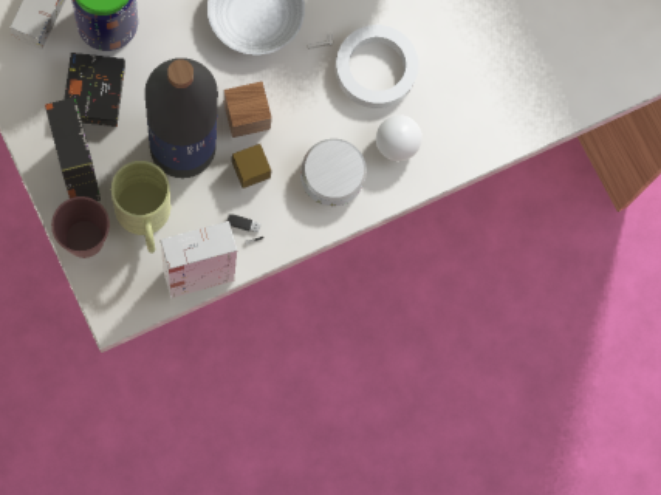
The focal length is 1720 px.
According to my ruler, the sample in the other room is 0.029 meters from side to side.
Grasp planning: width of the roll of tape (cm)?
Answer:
11 cm
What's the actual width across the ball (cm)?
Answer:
6 cm
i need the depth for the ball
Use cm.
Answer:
223 cm
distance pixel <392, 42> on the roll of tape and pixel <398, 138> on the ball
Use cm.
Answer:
15 cm
